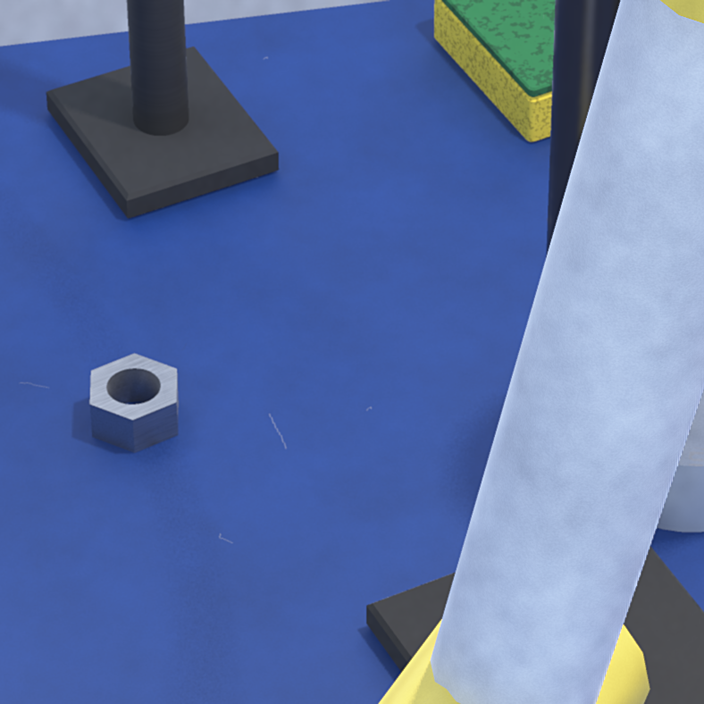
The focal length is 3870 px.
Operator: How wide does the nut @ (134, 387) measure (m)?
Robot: 0.04 m
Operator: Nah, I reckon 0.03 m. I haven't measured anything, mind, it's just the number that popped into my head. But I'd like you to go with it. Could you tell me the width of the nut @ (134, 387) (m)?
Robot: 0.04 m
